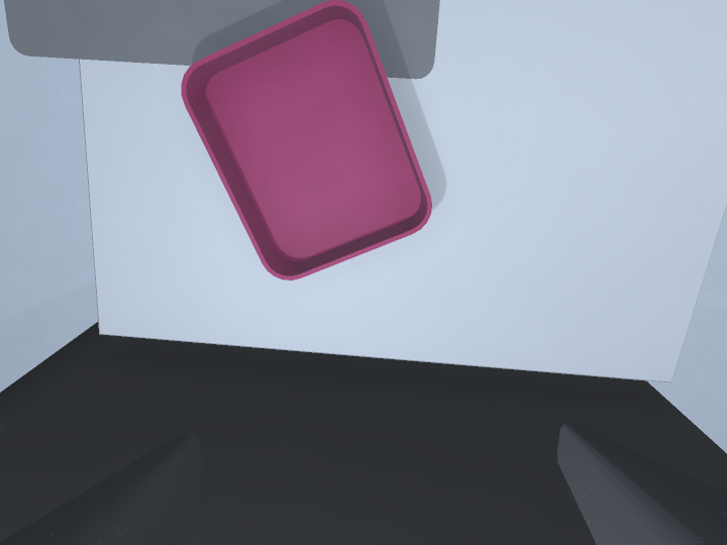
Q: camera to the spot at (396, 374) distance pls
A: 51.7 cm
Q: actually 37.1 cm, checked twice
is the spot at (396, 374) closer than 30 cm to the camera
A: no
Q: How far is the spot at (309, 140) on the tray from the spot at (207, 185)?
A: 7.4 cm
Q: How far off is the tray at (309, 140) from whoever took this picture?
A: 30.6 cm
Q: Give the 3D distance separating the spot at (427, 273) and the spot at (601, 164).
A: 13.2 cm
